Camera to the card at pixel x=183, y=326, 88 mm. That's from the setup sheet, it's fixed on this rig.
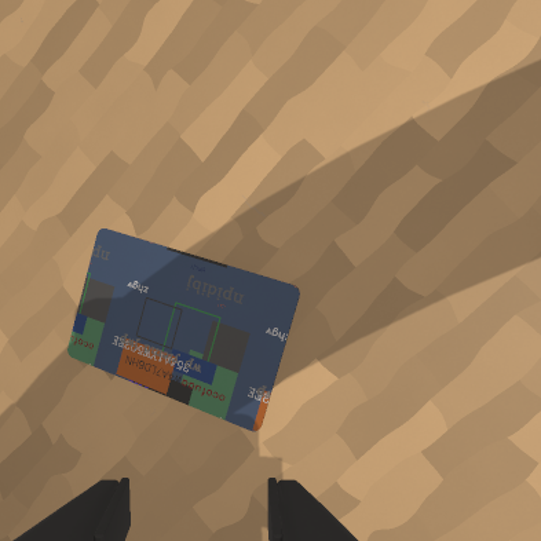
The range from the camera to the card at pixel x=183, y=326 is 88 mm.
